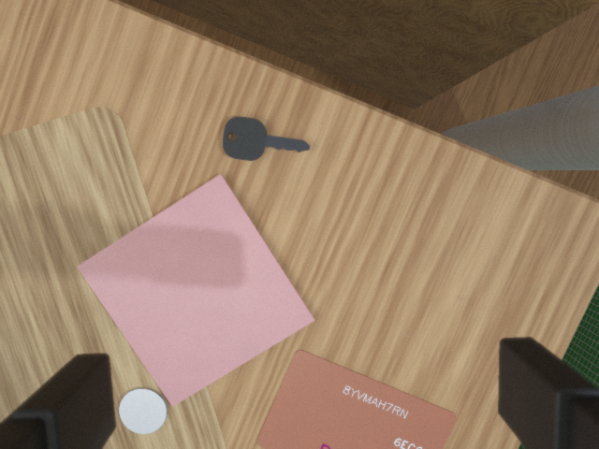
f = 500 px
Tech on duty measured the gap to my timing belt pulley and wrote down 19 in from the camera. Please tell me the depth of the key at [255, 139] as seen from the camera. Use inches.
9 in.
